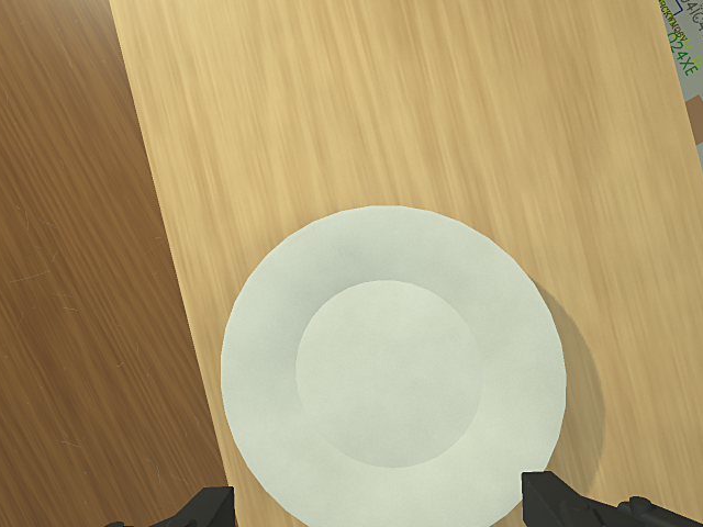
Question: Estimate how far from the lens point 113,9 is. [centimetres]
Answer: approximately 29 cm

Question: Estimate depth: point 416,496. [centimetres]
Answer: approximately 24.9 cm

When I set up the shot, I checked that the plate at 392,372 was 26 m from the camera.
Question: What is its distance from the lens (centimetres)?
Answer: 26 m can't be right. It looks like about 25.6 cm.

